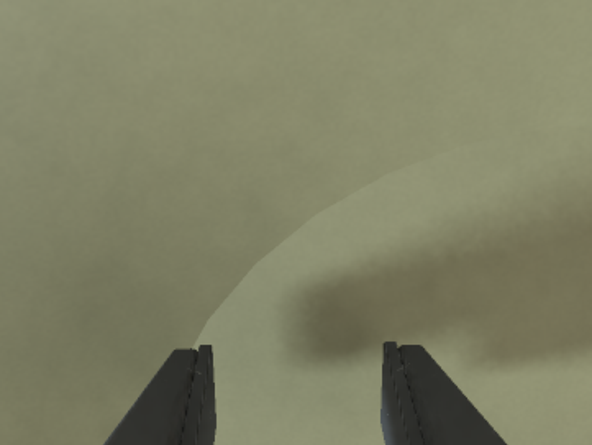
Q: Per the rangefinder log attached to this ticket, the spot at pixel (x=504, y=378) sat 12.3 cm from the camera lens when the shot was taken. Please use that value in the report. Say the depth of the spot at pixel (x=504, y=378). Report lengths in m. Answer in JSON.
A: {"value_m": 0.123}
